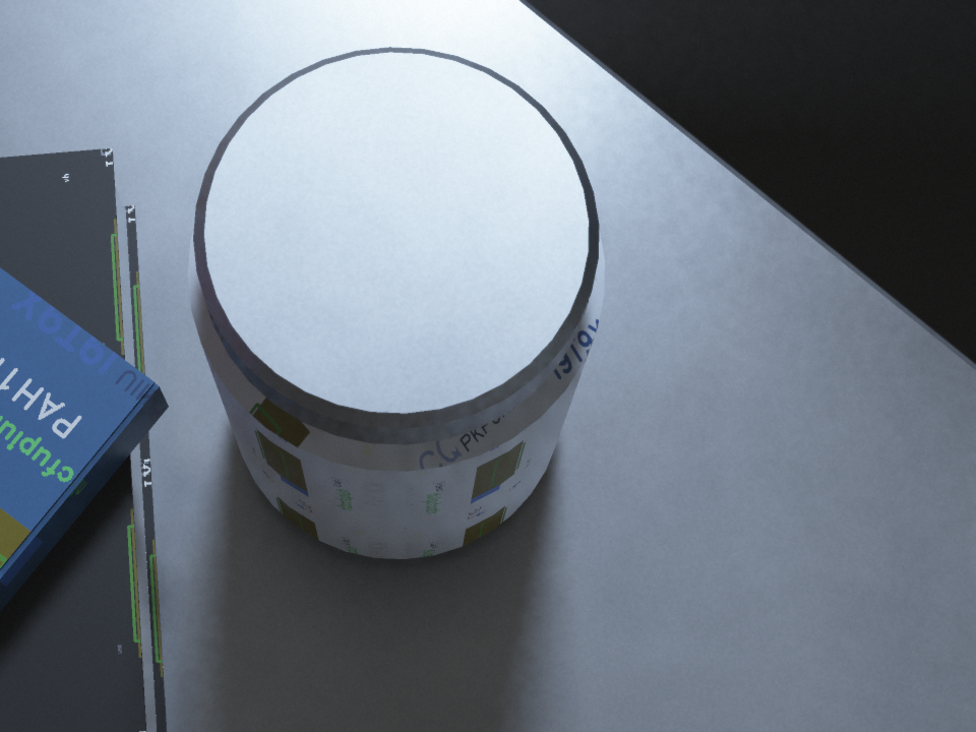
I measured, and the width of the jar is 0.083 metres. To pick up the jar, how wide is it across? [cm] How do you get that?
Physical size = 8.3 cm, as given
No estimate is needed, so the answer is 8.3 cm.
